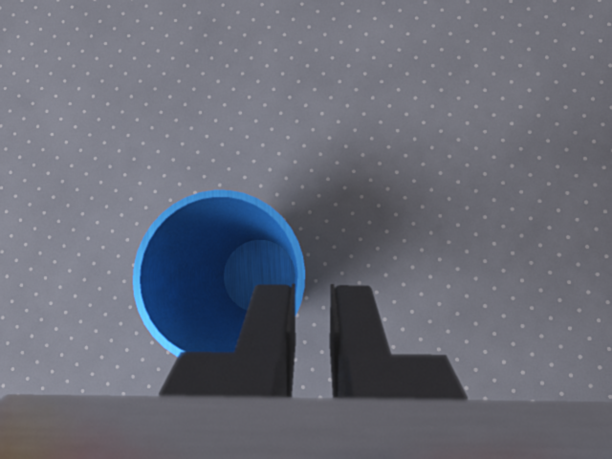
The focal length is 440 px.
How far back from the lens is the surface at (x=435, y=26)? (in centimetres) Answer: 29 centimeters
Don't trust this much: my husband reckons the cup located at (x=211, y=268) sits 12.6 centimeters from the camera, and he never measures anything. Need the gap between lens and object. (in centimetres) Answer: 26.1 centimeters
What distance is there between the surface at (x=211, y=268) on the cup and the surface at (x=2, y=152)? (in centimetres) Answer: 17.9 centimeters
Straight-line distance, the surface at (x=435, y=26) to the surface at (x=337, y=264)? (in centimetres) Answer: 16.9 centimeters
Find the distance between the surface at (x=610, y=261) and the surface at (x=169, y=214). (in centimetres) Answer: 25.5 centimeters
